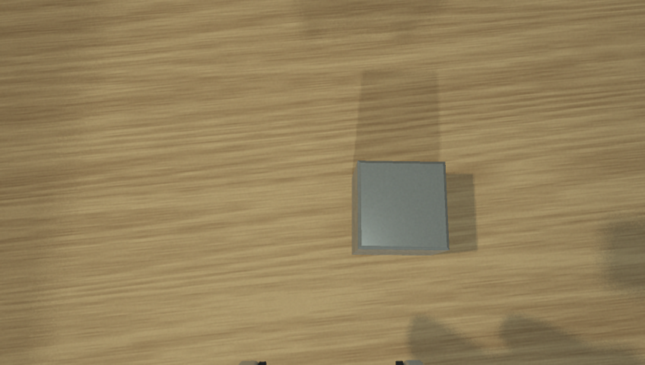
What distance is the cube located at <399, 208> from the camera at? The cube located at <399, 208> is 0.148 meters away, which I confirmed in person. The camera is 0.148 meters from the cube located at <399, 208>.
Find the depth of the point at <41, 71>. 0.187 meters from the camera.
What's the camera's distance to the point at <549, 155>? The depth is 0.182 meters.
